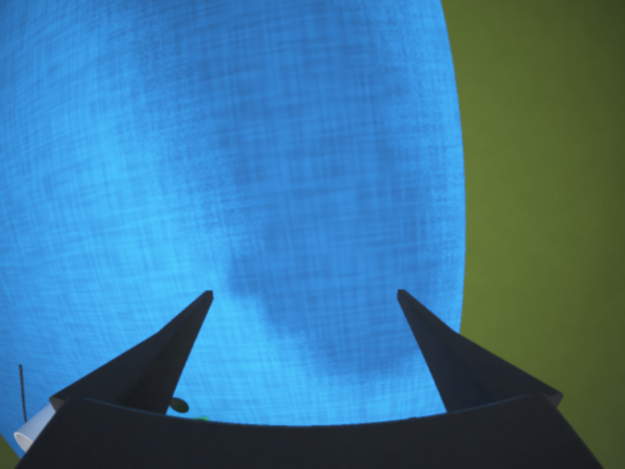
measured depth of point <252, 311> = 25 centimetres
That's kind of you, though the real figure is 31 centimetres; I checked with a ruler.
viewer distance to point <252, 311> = 31 centimetres
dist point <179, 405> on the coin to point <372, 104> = 42 centimetres
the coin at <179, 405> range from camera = 35 centimetres
